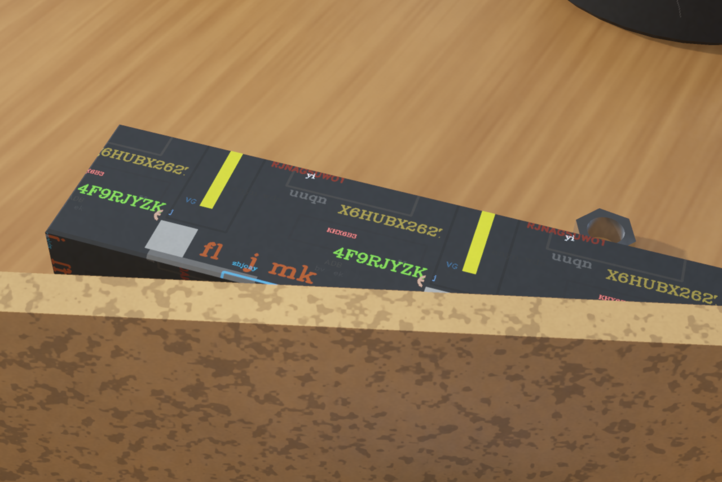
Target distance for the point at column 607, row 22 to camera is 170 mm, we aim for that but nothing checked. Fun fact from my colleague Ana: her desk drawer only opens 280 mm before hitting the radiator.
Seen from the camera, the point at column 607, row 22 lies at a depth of 434 mm.
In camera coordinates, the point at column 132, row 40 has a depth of 416 mm.
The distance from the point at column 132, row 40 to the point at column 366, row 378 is 213 mm.
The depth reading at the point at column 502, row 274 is 295 mm.
